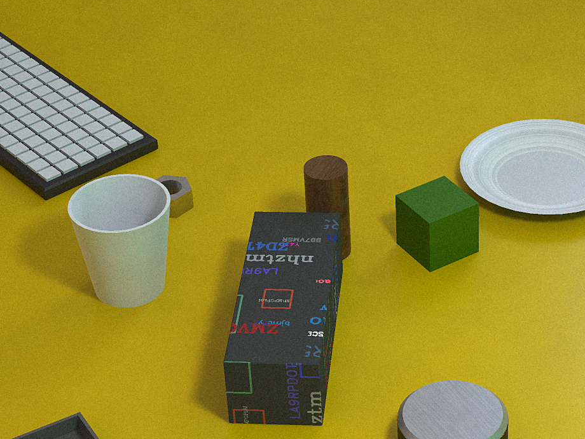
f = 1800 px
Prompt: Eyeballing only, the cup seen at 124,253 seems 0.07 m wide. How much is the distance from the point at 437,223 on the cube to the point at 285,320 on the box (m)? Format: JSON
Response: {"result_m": 0.19}

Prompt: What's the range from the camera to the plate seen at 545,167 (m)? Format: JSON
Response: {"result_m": 1.71}

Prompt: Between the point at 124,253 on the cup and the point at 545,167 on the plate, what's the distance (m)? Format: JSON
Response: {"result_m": 0.43}

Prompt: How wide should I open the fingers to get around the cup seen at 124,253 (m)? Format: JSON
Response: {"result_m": 0.08}

